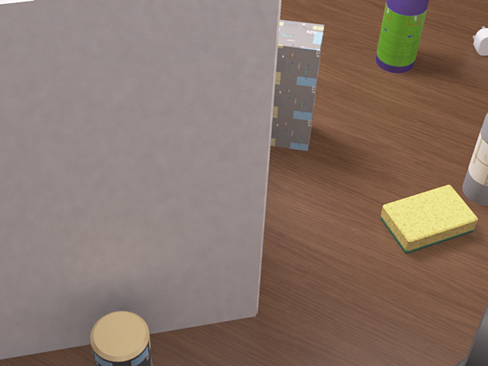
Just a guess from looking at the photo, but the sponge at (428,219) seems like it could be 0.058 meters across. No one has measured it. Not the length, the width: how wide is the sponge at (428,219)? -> 0.078 meters
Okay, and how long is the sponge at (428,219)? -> 0.117 meters
